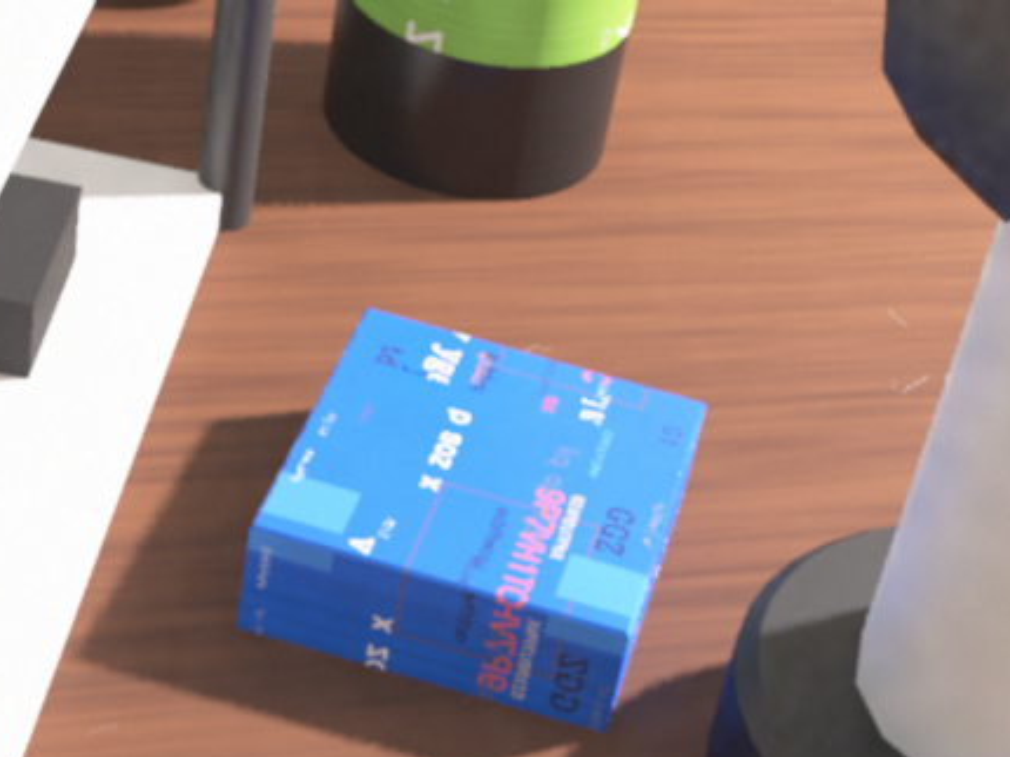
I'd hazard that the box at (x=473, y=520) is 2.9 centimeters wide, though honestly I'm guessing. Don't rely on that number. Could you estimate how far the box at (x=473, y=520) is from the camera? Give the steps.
True size: about 8.0 cm
Edges: (284, 462), (656, 569)
Size in the image = sqrt((656 - 284)^2 + (569 - 462)^2) = 387 px
Focal length: about 2710 px
Depth = focal length * true size / size in the image = 2710 * 8.0 / 387 = 56.0 cm
